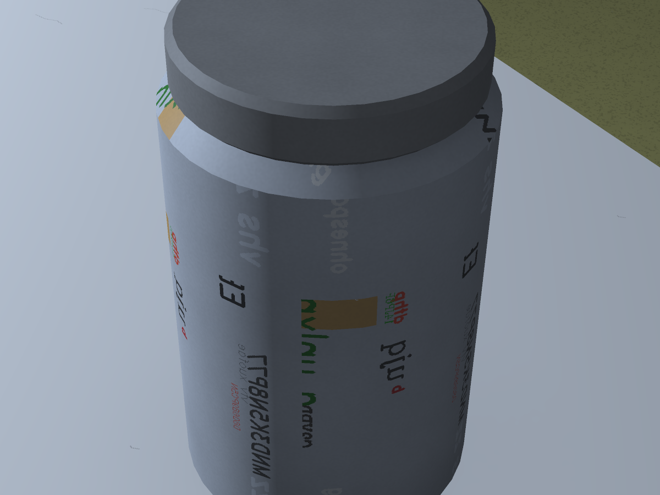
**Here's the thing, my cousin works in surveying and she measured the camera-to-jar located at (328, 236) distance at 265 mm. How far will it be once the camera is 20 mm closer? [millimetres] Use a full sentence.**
That comes to 245 mm.

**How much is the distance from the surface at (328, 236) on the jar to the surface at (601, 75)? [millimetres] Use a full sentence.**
Measured point to point, the surface at (328, 236) on the jar and the surface at (601, 75) are 1791 mm apart.

